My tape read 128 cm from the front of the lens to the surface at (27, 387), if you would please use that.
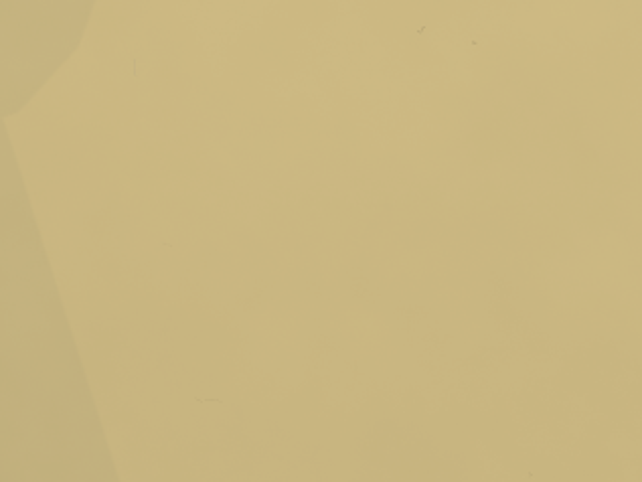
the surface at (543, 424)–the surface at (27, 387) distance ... 21 cm.
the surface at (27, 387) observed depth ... 128 cm.
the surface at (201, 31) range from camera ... 120 cm.
